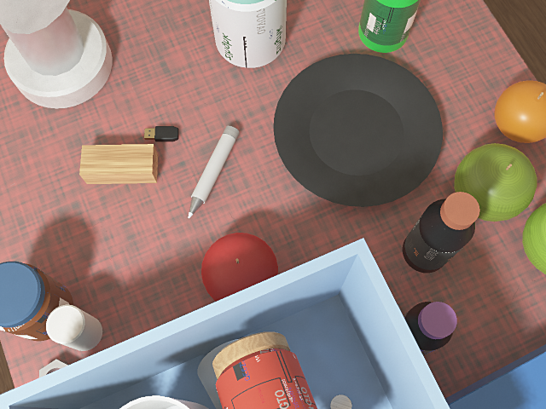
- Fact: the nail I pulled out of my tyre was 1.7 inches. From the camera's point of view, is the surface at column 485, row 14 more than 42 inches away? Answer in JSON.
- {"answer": false}
